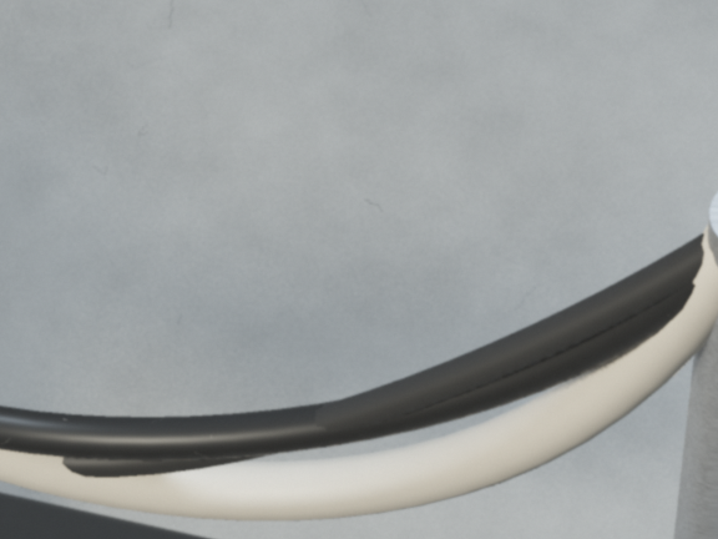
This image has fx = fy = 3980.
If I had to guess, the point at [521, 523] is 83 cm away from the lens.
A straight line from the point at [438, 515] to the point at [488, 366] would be 24.7 cm long.
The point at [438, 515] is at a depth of 104.1 cm.
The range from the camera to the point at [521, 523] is 104 cm.
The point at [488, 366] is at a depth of 79.8 cm.
